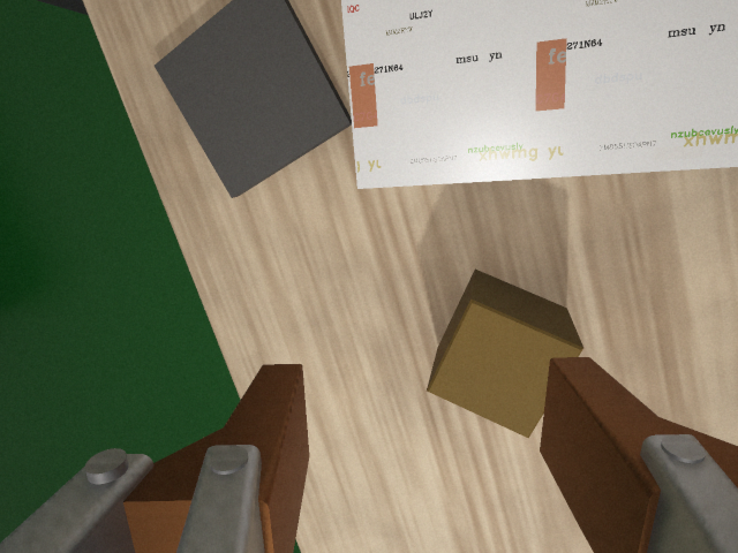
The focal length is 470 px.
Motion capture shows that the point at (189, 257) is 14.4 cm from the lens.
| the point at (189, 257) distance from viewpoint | 14.4 cm |
